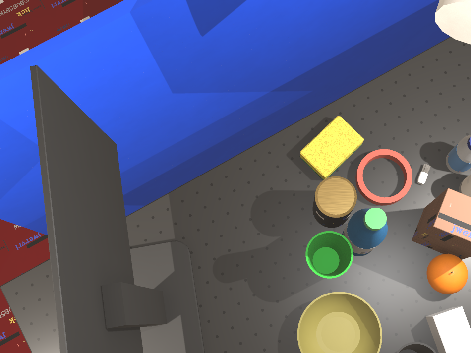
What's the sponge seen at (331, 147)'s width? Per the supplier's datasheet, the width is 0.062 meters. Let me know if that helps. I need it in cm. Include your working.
Real size = 6.2 cm (from the question)
No estimate is needed, so the answer is 6.2 cm.
